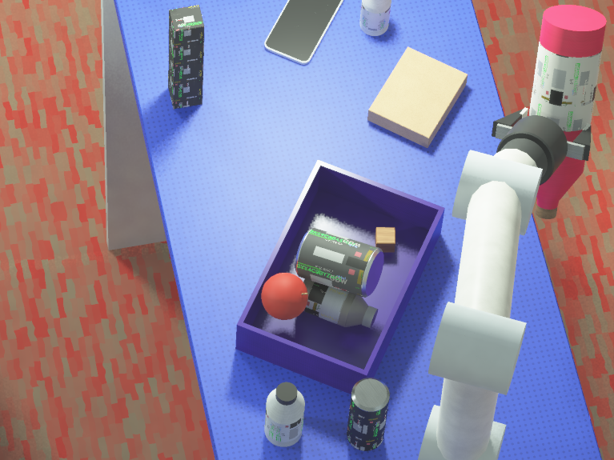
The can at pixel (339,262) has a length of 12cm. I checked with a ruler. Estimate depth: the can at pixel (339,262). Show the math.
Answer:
True size ≈ 12.0 cm, as given
Edge pixels: (298, 249), (380, 275)
Apparent size = √((380 - 298)² + (275 - 249)²) = 86 px
Focal length ≈ 3240 px
Depth = focal length × true size / apparent size = 3240 × 12.0 / 86 = 452.1 cm
